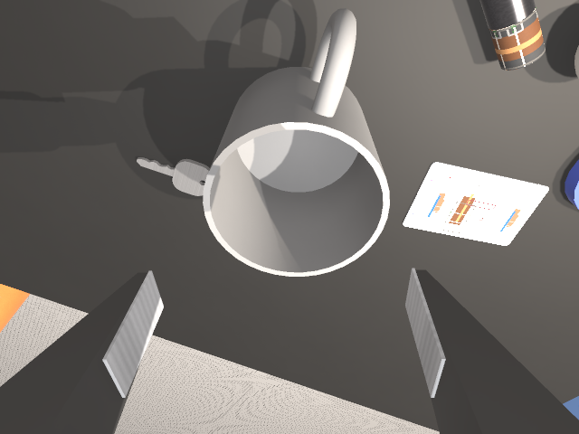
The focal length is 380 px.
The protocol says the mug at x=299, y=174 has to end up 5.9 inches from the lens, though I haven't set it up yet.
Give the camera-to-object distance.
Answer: 9.7 inches.
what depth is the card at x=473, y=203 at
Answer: 10.2 inches.
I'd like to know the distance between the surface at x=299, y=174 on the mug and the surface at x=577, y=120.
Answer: 6.8 inches.
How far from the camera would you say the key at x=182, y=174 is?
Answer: 9.8 inches.
